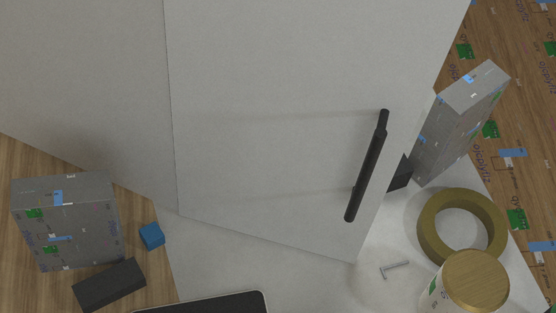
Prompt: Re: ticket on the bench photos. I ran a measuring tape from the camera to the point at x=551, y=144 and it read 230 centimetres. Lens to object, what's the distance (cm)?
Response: 230 centimeters.

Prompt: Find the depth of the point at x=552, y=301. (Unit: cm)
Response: 200.6 centimeters.

